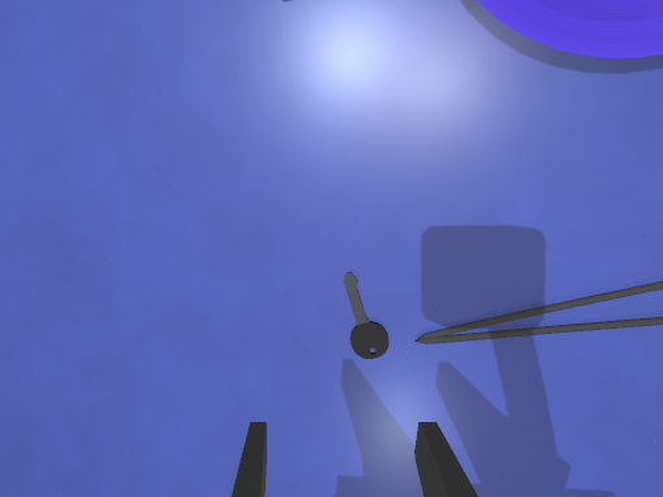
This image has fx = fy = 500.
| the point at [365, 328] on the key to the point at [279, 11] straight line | 16.7 cm |
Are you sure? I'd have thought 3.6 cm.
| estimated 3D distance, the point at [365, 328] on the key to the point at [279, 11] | 16.7 cm |
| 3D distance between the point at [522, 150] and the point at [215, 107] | 15.5 cm |
